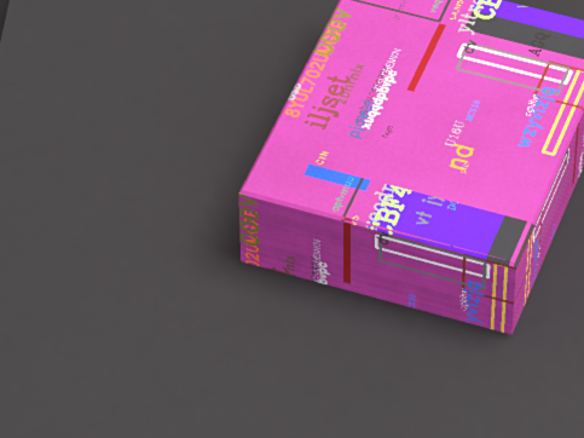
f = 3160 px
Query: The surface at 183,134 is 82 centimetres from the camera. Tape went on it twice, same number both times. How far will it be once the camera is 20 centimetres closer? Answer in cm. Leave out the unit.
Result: 62
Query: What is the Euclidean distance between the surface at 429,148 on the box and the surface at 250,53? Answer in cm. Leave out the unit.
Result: 8
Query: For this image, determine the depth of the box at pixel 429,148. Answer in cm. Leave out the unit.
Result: 77.9
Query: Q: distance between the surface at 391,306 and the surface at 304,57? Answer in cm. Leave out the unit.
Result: 9
